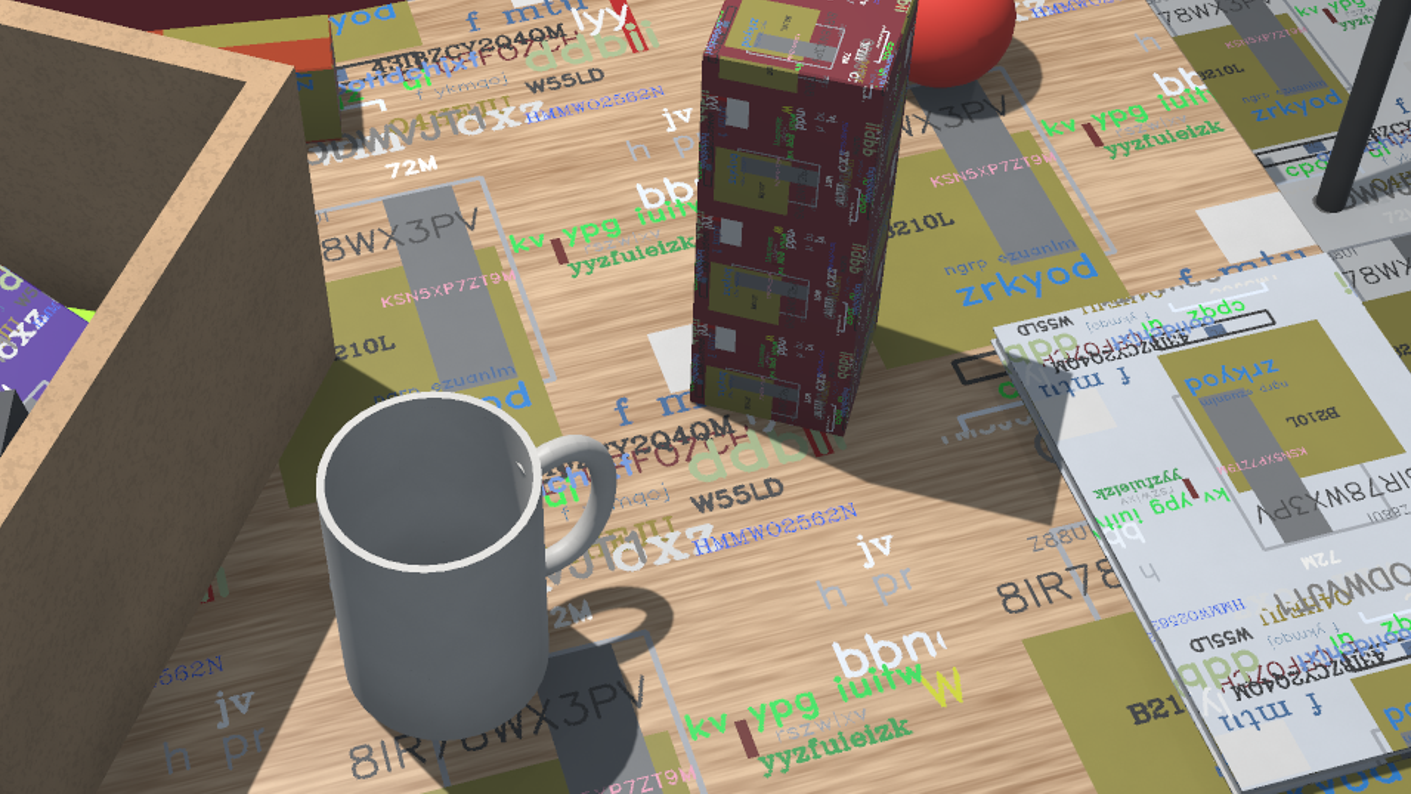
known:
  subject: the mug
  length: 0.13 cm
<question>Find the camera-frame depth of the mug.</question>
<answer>0.864 m.</answer>
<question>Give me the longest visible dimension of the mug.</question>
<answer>About 0.131 m, going by the photo. Is 0.13 cm a typo?</answer>
